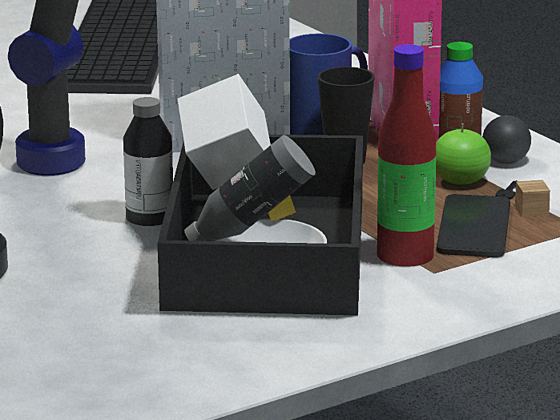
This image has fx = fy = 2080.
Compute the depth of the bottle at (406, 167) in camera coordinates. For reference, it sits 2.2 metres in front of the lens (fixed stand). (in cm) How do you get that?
Distance from the camera = 220.0 cm (your figure)
There's nothing to calculate: the depth is 220.0 cm.
